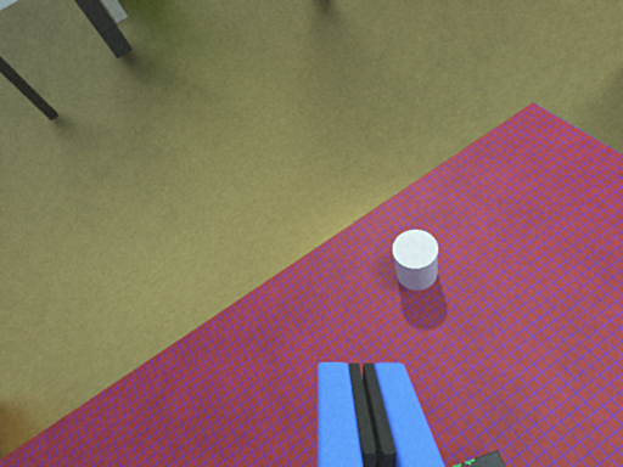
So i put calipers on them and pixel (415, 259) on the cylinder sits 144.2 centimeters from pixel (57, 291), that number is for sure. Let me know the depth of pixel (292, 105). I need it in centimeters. 161 centimeters.
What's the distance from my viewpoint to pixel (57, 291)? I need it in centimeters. 140.3 centimeters.
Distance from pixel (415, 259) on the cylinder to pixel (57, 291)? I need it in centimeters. 144.2 centimeters.
